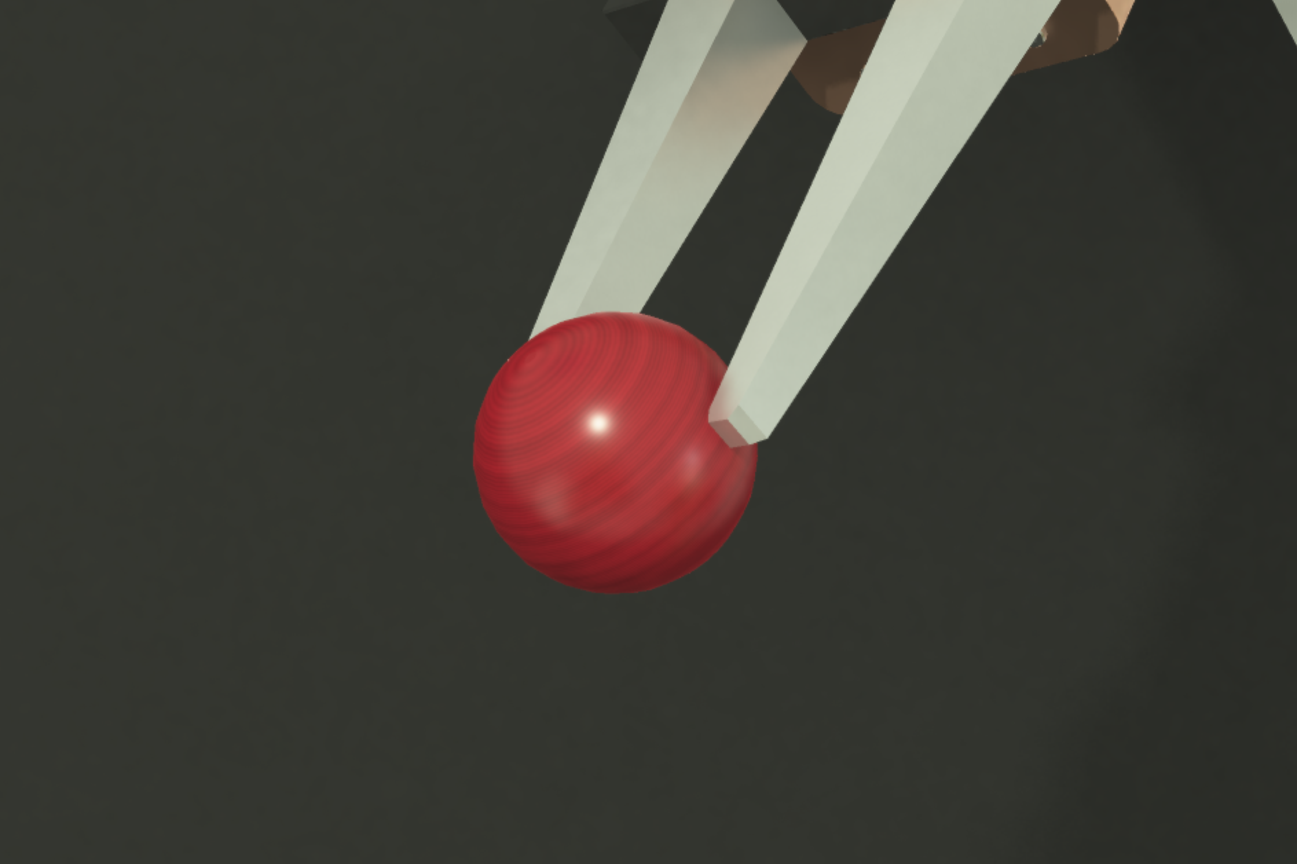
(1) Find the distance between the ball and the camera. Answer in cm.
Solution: 34.9
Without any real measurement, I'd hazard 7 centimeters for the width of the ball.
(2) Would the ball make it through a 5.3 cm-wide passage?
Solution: Yes
